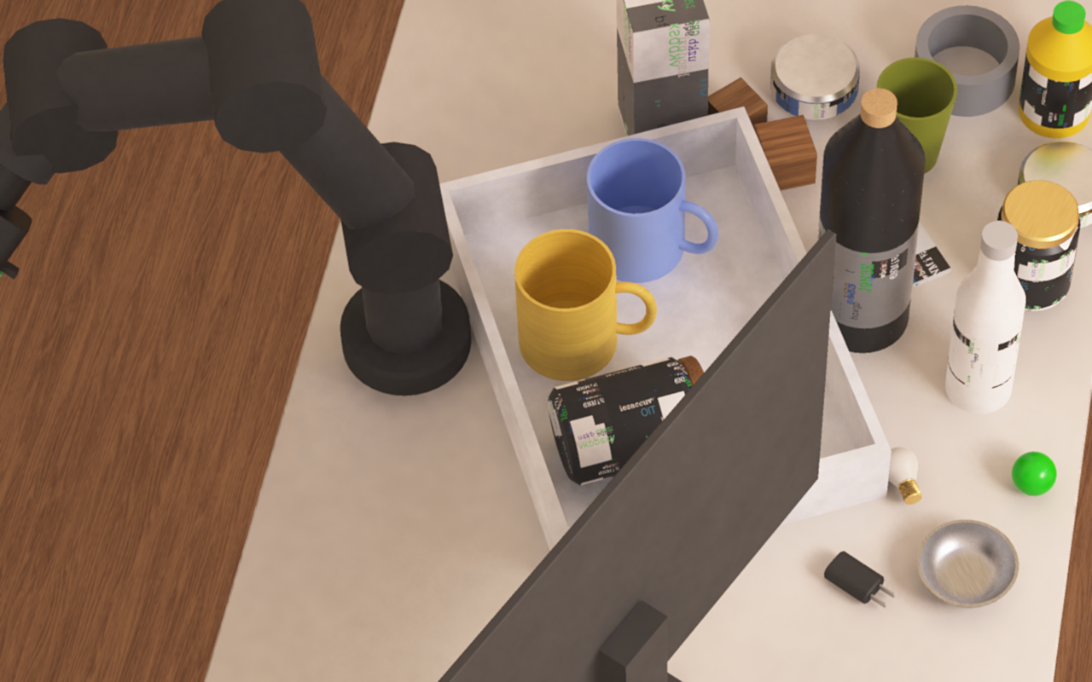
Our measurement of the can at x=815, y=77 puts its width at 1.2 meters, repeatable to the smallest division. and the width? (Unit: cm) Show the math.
1.2 meters can't be right, so I'll go by the picture.
Depth ≈ 319.4 cm
Endpoints: (770, 76), (858, 76)
Apparent size = 858 - 770 = 88 px
Focal length ≈ 3350 px
True size = depth * apparent size / focal length = 319.4 * 88 / 3350 = 8.4 cm
